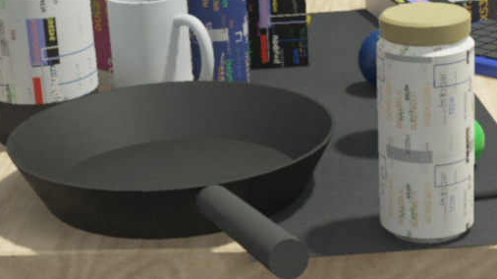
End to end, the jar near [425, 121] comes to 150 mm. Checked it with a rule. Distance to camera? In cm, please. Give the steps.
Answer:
Actual size ≈ 15.0 cm (as stated)
Endpoints: (425, 3), (425, 242)
Apparent size = 242 - 3 = 239 px
Focal length ≈ 1220 px
Distance from the camera = focal length × actual size / apparent size = 1220 × 15.0 / 239 = 76.6 cm
